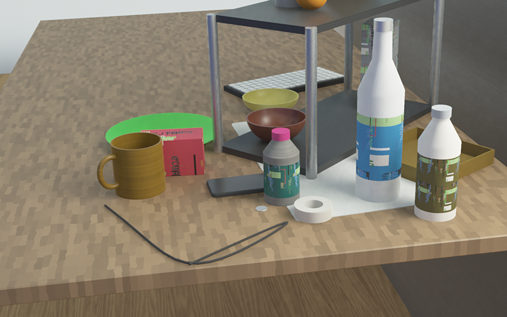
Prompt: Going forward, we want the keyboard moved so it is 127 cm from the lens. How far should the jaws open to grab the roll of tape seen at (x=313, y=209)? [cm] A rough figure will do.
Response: approximately 6 cm

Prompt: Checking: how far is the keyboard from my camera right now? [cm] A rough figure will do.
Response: approximately 189 cm

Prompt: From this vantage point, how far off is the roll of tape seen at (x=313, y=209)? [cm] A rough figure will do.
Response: approximately 119 cm

